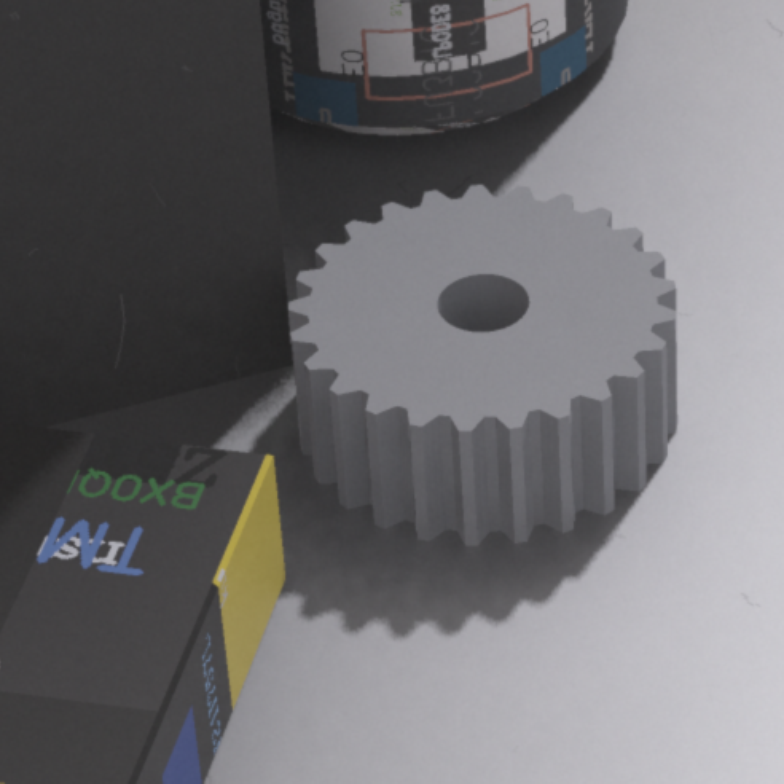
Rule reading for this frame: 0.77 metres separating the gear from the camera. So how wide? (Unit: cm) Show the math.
Distance ≈ 77.0 cm (given)
Opposite edges: (294, 364), (676, 364)
Size in pixels = 676 - 294 = 382 px
Focal length ≈ 3740 px
True size = distance * size in pixels / focal length = 77.0 * 382 / 3740 = 7.9 cm
